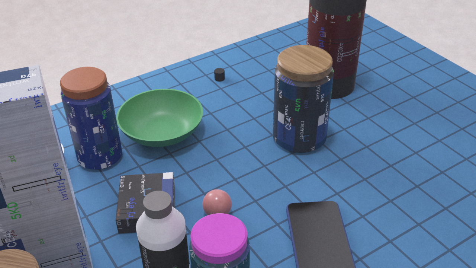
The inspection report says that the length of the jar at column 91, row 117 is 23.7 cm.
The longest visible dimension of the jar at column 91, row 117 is 23.7 cm.
